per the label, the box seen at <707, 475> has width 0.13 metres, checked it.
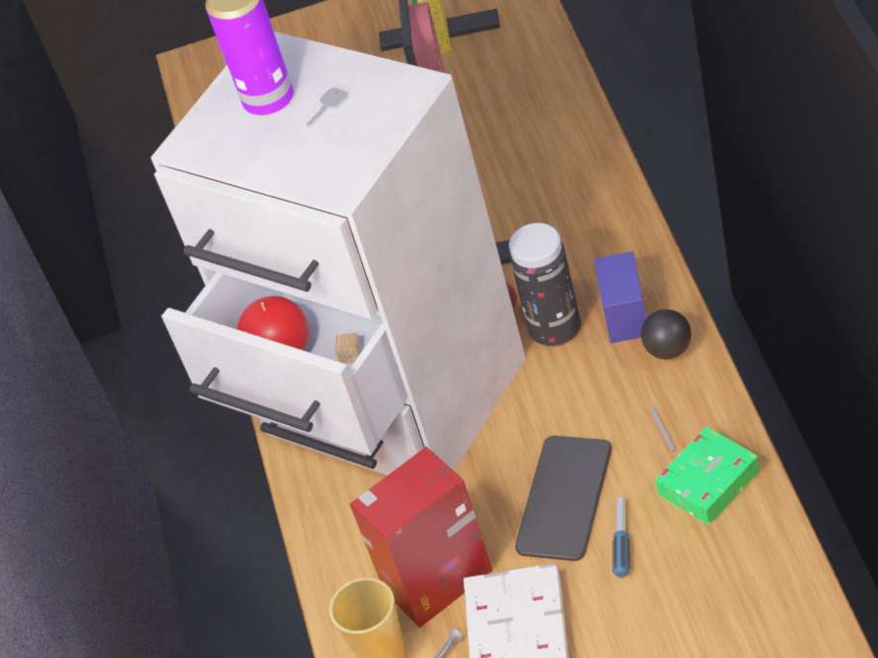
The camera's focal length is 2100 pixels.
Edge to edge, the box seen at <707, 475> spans 0.13 metres.
